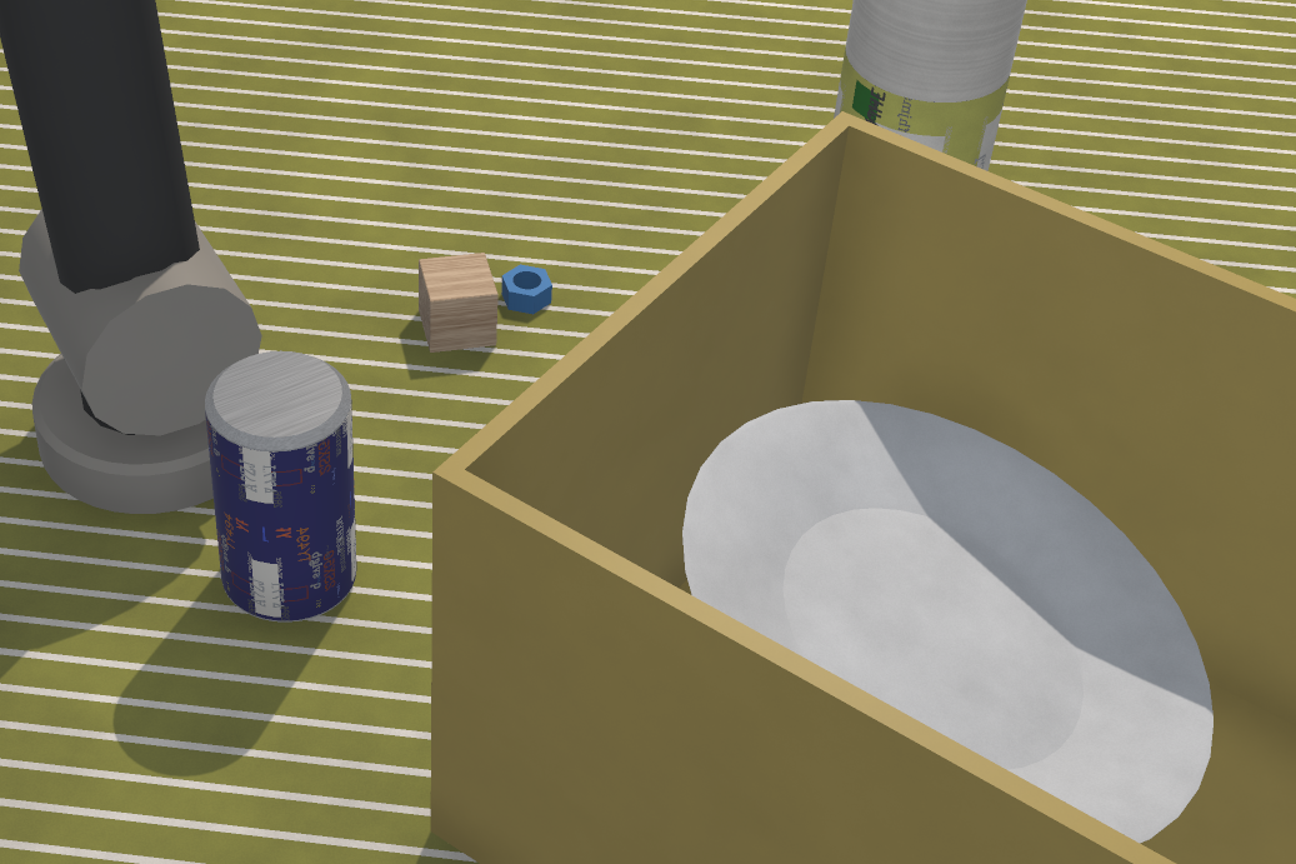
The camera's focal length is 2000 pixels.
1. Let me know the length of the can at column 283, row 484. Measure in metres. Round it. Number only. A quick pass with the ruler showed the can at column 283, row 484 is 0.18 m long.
0.18
